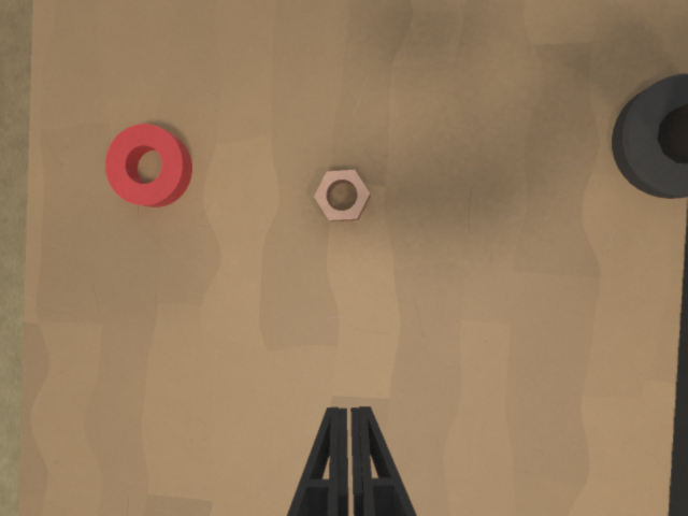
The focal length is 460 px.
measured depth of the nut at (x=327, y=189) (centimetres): 36.3
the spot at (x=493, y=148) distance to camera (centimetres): 36.9
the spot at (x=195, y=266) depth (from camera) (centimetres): 39.7
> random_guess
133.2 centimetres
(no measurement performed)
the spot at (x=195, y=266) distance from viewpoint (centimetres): 39.7
